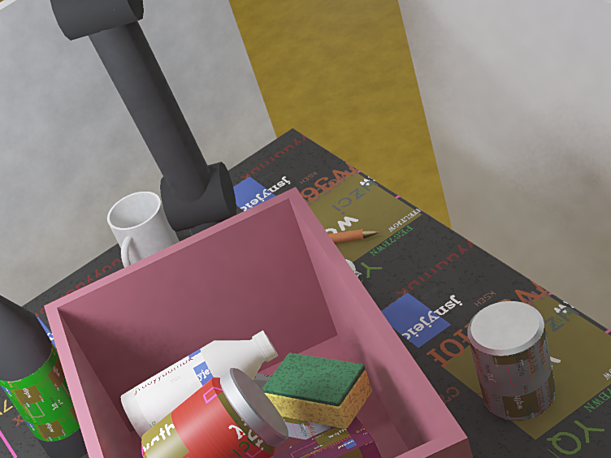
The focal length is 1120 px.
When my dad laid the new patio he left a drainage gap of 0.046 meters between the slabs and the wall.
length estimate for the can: 0.125 meters
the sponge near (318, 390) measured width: 0.064 meters
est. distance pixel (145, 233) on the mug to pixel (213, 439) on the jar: 0.571 meters
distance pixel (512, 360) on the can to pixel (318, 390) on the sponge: 0.202 meters
